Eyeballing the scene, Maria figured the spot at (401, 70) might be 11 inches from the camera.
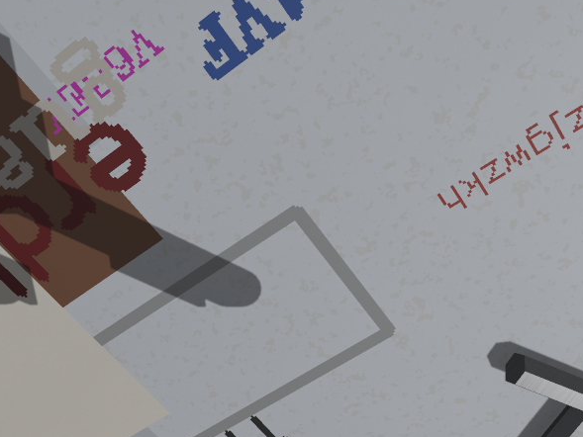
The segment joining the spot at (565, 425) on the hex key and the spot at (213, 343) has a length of 3.7 inches.
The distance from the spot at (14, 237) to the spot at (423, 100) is 3.8 inches.
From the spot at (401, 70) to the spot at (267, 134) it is 1.2 inches.
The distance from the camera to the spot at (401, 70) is 5.1 inches.
